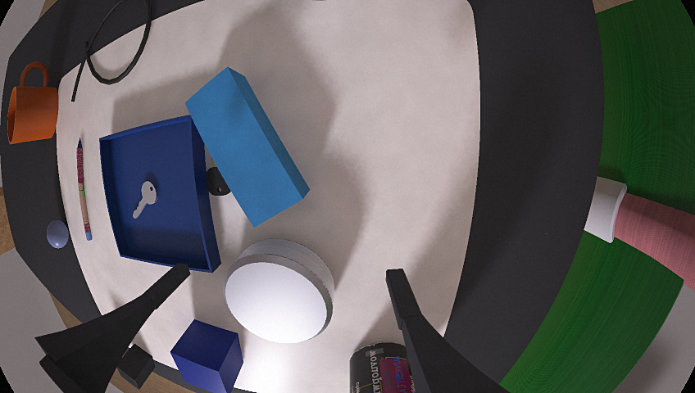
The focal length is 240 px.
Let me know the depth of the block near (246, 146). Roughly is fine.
The block near (246, 146) sits about 5in away.
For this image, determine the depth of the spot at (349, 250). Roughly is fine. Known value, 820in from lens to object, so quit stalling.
That 820in doesn't fit this picture. I'd estimate 7in.
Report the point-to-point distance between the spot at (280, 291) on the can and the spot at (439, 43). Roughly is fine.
About 8in, straight-line.
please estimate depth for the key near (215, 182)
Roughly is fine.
The camera is 7in from the key near (215, 182).
